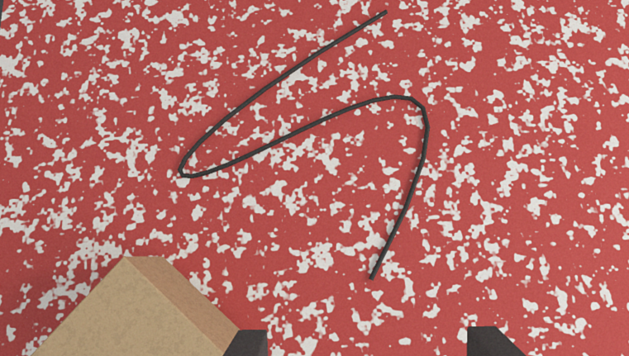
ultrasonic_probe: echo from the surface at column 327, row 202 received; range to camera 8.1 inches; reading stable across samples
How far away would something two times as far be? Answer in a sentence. It works out to 16.2 inches.
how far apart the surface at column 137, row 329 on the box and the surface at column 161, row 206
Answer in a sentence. I get 2.8 inches.
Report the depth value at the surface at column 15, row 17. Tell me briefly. 9.5 inches.
